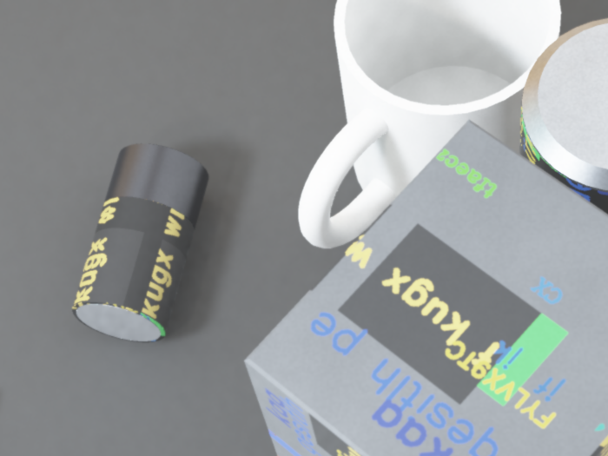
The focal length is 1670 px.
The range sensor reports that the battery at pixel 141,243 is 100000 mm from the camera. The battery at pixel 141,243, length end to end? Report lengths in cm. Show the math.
100000 mm can't be right, so I'll go by the picture.
Distance: about 57.5 cm
Endpoints: (113, 337), (170, 147)
Apparent size = sqrt((170 - 113)^2 + (337 - 147)^2) = 198 px
Real size = distance * apparent size / focal length = 57.5 * 198 / 1670 = 6.8 cm
